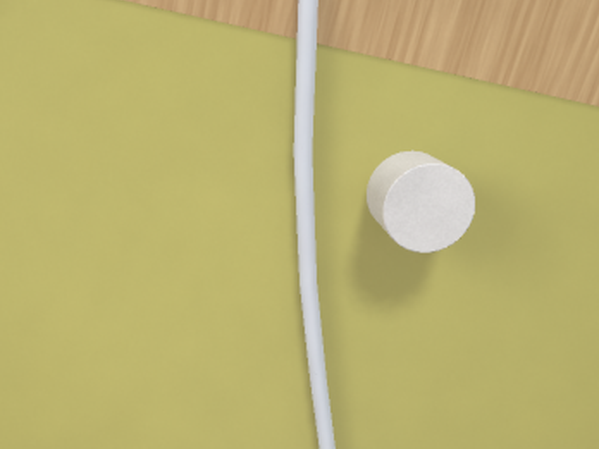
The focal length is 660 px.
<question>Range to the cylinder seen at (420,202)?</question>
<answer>178 millimeters.</answer>
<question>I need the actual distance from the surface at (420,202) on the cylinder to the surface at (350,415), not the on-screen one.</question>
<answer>80 millimeters.</answer>
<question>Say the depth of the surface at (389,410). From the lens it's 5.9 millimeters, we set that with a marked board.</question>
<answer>5.9 millimeters can't be right. It looks like about 218 millimeters.</answer>
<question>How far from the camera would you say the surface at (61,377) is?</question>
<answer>201 millimeters.</answer>
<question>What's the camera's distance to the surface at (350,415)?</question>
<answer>217 millimeters.</answer>
